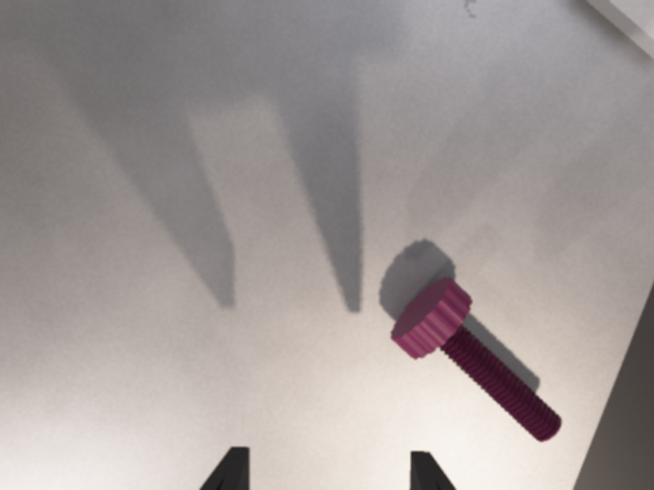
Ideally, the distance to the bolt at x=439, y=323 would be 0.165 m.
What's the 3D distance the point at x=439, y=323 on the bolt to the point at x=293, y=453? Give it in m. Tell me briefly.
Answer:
Just about 0.054 m.
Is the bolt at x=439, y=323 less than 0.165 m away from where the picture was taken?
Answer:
Yes
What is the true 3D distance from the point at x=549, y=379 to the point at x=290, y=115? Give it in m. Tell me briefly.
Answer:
About 0.089 m, straight-line.
